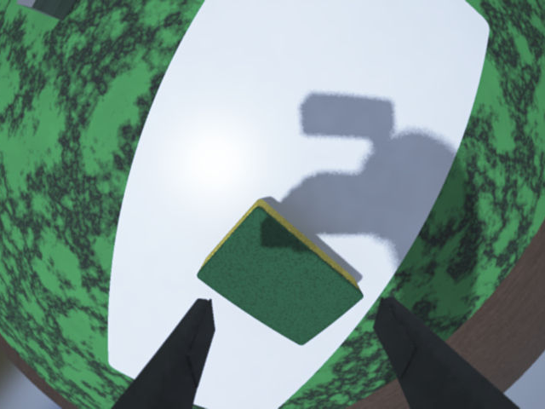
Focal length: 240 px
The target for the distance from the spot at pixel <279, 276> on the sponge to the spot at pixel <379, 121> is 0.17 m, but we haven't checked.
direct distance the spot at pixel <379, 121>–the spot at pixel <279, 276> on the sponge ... 0.128 m
